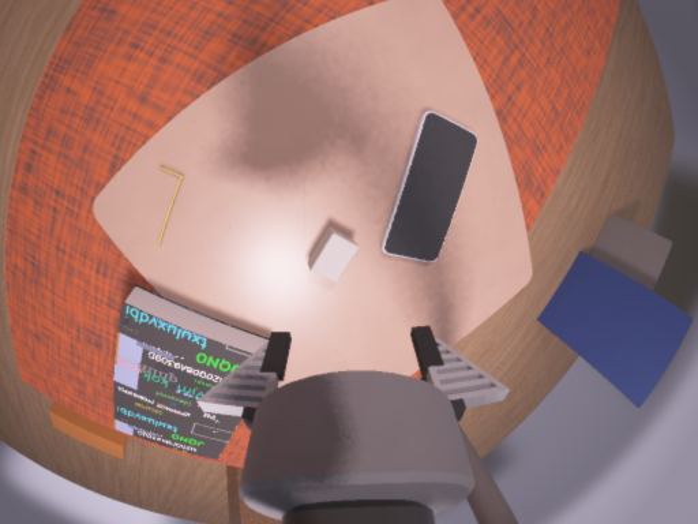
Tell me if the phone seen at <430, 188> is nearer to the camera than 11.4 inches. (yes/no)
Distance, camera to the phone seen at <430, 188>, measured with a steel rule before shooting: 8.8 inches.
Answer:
Yes.
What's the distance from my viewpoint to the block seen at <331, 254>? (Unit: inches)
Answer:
8.4
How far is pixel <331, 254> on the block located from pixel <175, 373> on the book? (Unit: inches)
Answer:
6.8
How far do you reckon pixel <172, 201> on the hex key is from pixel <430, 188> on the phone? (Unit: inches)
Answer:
8
